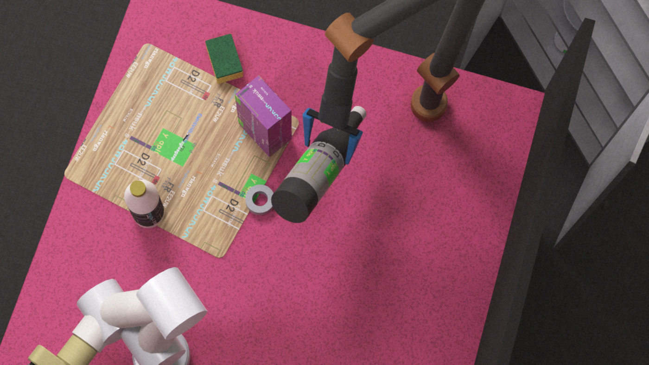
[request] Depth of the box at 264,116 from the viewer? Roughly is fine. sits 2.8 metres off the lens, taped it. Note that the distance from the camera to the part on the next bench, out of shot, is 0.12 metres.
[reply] In camera coordinates, the box at 264,116 has a depth of 2.8 metres.
